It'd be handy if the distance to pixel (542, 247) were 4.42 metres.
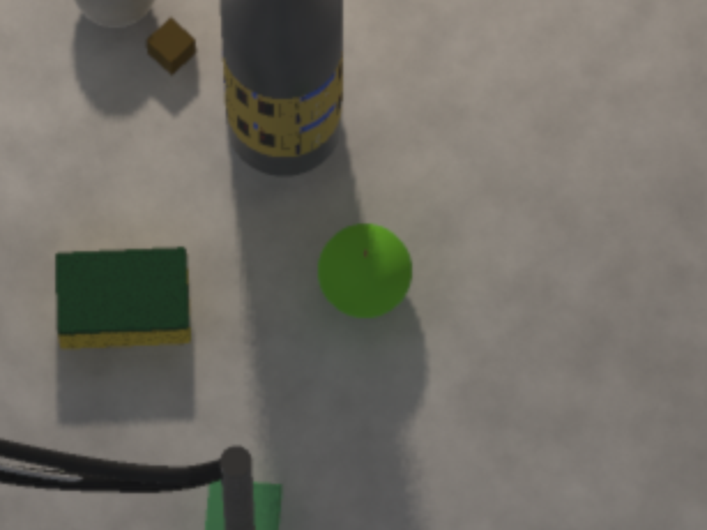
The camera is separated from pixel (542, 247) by 3.36 metres.
